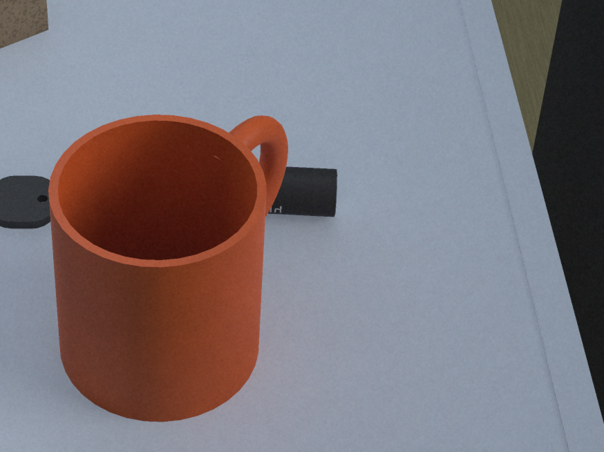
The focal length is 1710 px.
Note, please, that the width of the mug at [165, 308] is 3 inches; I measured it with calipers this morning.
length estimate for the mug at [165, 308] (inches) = 5
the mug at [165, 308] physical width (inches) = 3
